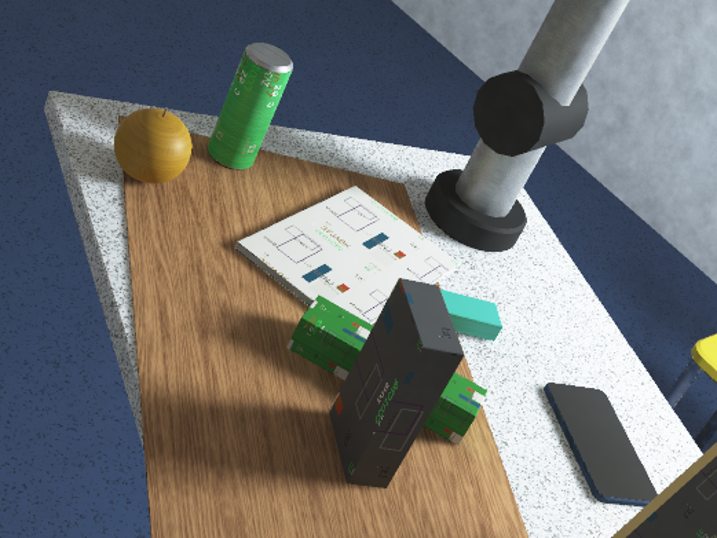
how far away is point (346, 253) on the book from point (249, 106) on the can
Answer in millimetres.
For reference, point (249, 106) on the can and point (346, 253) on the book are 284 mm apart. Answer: 284 mm
